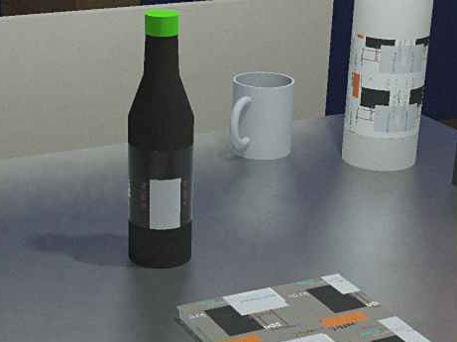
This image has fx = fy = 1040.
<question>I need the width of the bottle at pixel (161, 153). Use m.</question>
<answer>0.058 m</answer>
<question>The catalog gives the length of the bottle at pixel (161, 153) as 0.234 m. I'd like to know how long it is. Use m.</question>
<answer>0.234 m</answer>
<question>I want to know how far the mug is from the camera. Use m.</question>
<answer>1.227 m</answer>
